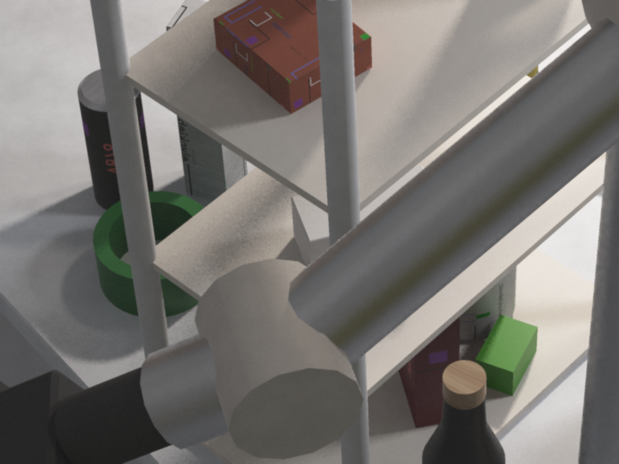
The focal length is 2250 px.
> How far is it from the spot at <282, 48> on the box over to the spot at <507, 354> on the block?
41.8 centimeters
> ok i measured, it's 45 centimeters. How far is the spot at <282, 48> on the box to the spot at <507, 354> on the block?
45 centimeters
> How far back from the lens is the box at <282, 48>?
161.4 centimeters
